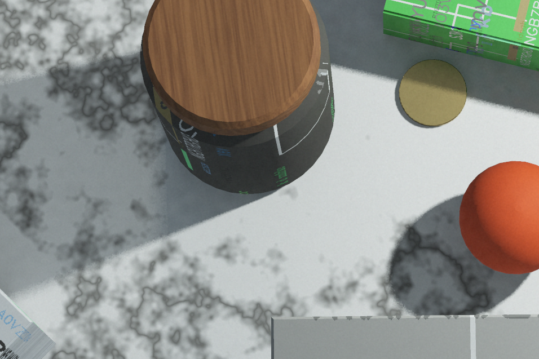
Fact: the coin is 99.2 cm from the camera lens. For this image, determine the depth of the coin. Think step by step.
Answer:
Distance from the camera: about 99.2 cm (given)
No estimate is needed, so the answer is 99.2 cm.
